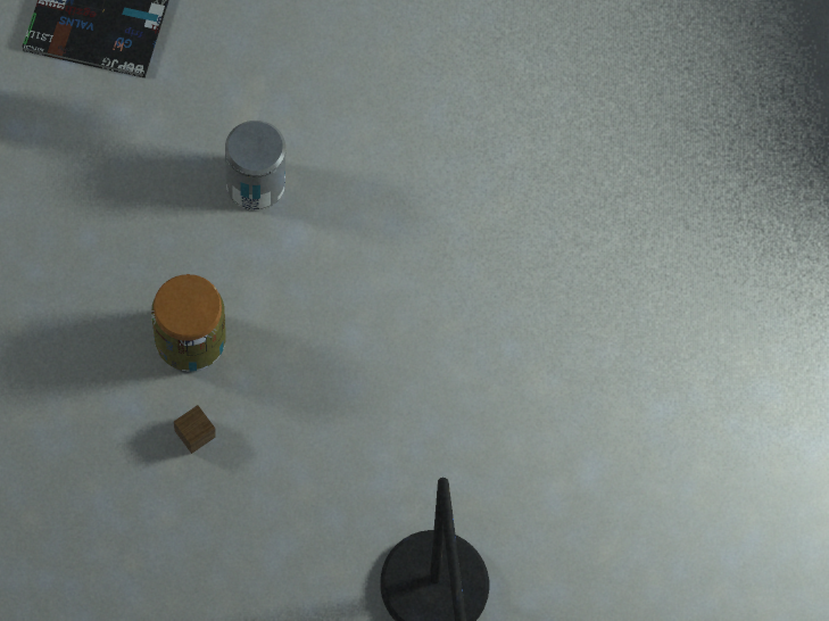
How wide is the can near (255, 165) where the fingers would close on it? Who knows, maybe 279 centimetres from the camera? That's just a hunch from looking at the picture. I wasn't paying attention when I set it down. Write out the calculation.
Distance ≈ 251.9 cm
Edge pixels: (225, 165), (284, 165)
Size in pixels = 284 - 225 = 59 px
Focal length ≈ 2090 px
Real size = distance × size in pixels / focal length = 251.9 × 59 / 2090 = 7.1 cm
